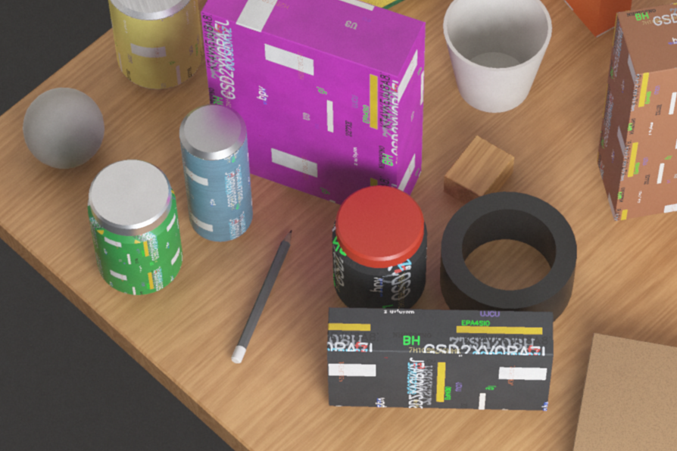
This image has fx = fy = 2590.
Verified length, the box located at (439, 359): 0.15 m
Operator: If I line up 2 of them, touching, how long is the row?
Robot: 0.3 m.
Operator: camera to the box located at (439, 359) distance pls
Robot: Around 1.73 m.
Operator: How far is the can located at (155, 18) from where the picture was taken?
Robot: Around 1.85 m.
